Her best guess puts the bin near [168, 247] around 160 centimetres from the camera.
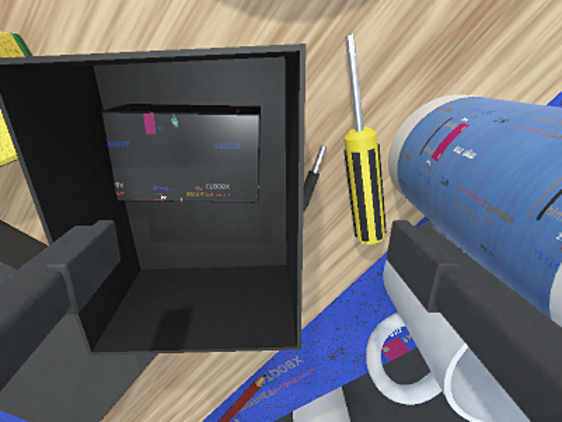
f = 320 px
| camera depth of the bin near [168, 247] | 21.8 centimetres. |
